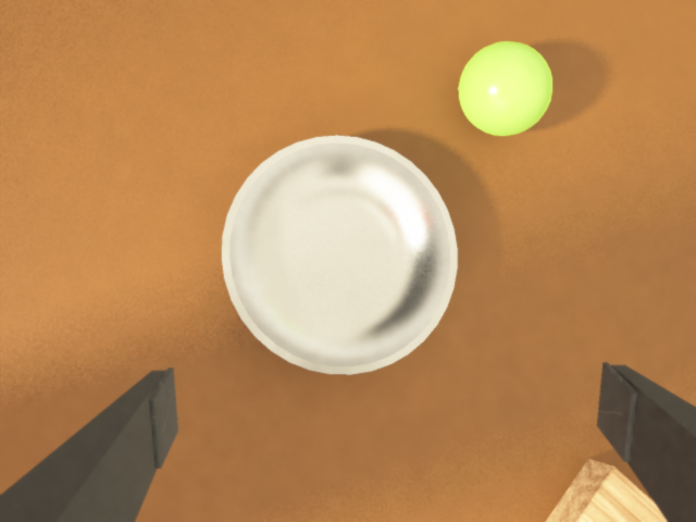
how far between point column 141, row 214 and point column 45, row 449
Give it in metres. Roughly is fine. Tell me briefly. Around 0.1 metres.
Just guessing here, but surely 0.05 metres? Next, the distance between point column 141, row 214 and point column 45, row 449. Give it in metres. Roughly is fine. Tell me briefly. roughly 0.1 metres
